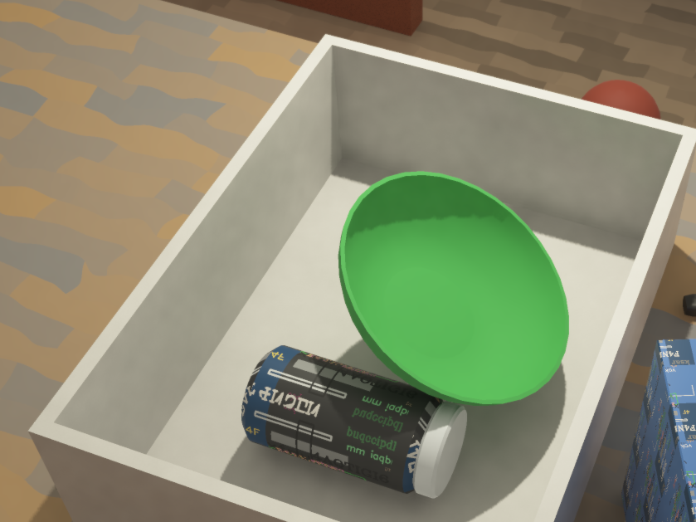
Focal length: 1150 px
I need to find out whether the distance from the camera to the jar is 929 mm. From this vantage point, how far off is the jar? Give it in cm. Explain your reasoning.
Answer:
Real size ≈ 14.5 cm
Endpoints: (247, 385), (458, 456)
Size in the image = sqrt((458 - 247)^2 + (456 - 385)^2) = 223 px
Distance = focal length * real size / size in the image = 1150 * 14.5 / 223 = 74.8 cm
